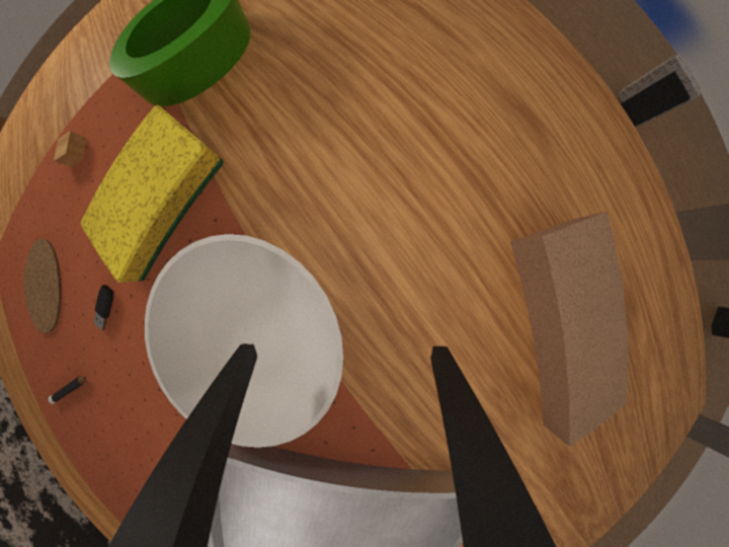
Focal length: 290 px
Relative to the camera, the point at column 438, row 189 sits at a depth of 17 centimetres.
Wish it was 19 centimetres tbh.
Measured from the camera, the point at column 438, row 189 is 17 centimetres away.
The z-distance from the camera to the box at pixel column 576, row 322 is 13 centimetres.
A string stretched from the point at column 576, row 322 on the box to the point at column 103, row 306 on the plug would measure 32 centimetres.
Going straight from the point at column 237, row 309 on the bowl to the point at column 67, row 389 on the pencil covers 23 centimetres.
